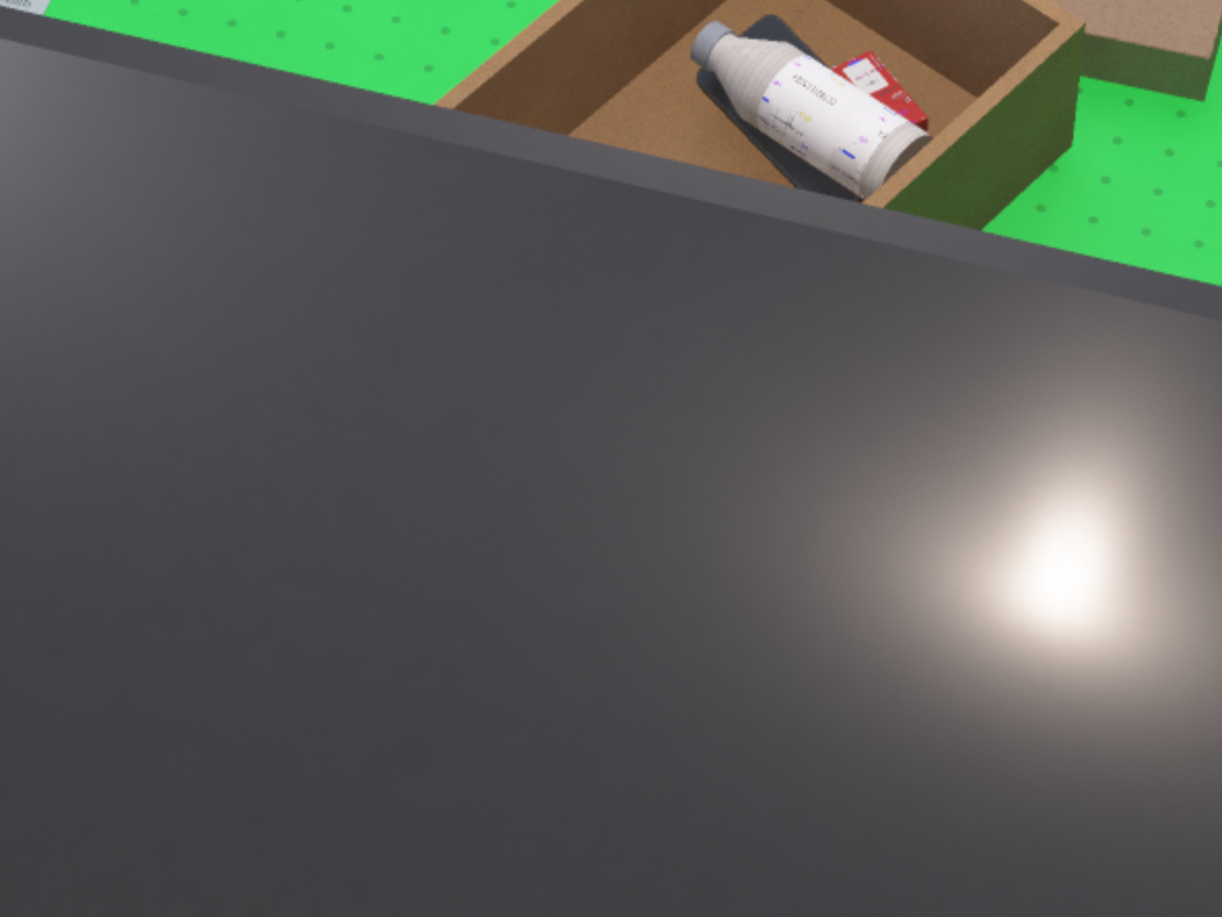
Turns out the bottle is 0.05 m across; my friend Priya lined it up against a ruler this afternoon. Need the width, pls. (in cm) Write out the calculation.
Real size ≈ 5.0 cm (as stated)
Answer: 5.0 cm
